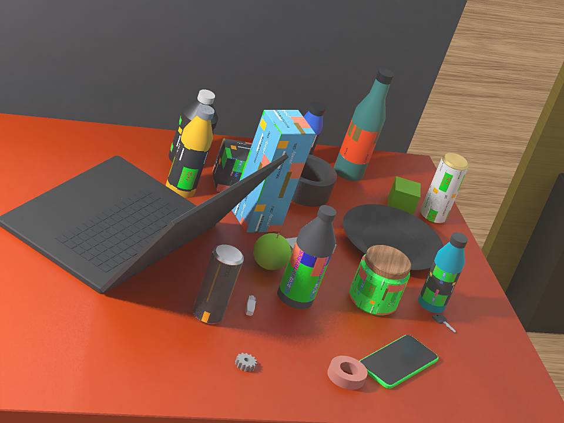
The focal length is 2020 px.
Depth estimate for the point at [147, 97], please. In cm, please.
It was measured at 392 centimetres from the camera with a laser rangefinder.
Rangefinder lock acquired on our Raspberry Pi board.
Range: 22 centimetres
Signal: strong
392 centimetres

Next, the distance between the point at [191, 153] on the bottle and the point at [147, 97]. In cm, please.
34 centimetres

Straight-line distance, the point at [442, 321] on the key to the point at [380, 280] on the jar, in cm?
16 centimetres

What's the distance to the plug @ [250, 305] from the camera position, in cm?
344 centimetres

